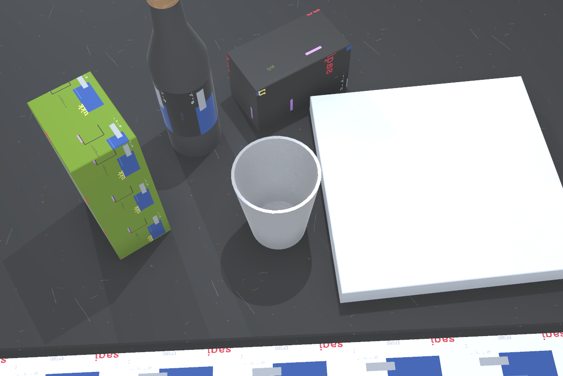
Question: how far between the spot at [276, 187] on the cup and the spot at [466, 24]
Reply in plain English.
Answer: Looks like 354 mm.

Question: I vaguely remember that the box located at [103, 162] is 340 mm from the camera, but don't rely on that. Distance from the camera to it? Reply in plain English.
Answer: Approximately 537 mm.

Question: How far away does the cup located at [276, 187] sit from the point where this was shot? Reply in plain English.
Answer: It's roughly 682 mm from the lens.

